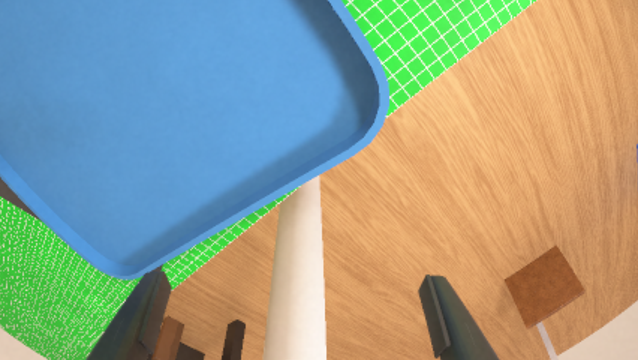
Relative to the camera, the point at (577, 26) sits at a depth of 88.8 cm.
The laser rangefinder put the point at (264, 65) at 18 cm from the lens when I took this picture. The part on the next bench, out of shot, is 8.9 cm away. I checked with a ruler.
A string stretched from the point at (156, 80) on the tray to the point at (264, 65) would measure 7.2 cm.
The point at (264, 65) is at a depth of 18 cm.
